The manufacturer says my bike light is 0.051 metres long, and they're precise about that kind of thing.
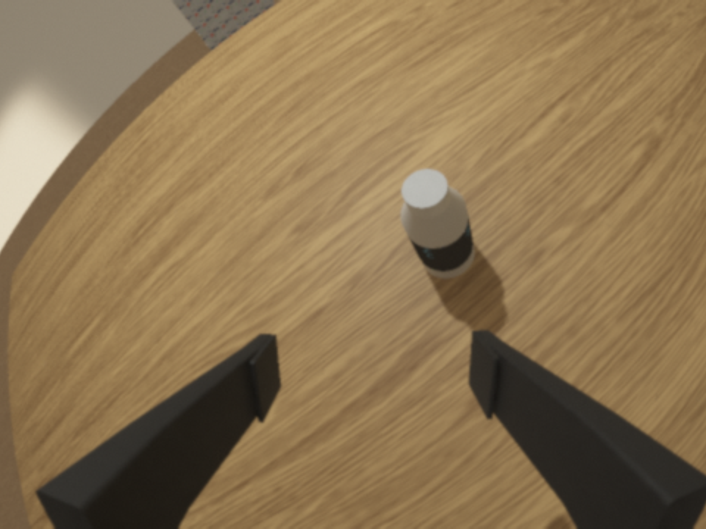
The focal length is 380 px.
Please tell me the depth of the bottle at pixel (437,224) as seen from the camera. 0.242 metres
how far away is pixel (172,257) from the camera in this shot 0.45 metres
